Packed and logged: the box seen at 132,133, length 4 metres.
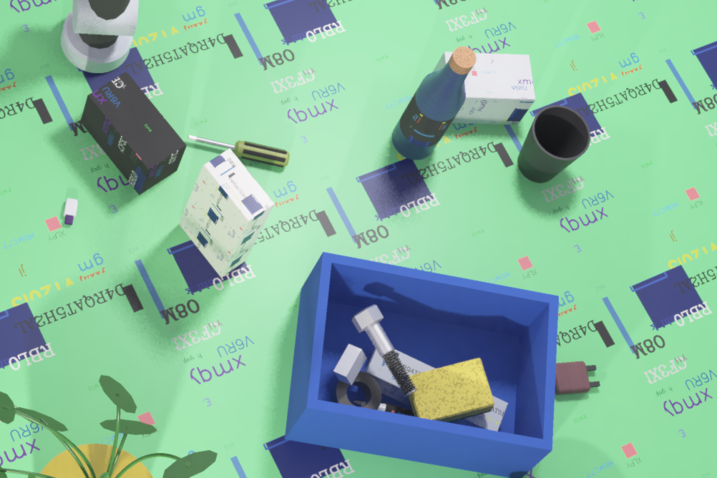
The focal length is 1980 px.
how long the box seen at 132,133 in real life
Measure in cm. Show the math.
4 metres can't be right, so I'll go by the picture.
Depth ≈ 247.3 cm
Edge pixels: (98, 89), (167, 176)
Span in the image = sqrt((167 - 98)^2 + (176 - 89)^2) = 111 px
True span = depth * span in the image / focal length = 247.3 * 111 / 1980 = 13.9 cm
